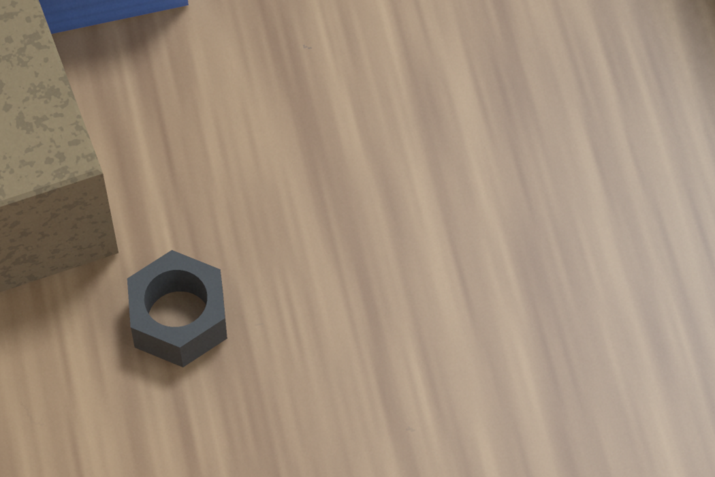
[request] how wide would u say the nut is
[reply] 19 mm
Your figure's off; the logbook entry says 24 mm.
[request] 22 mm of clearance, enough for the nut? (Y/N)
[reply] N
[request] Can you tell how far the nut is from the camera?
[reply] 619 mm
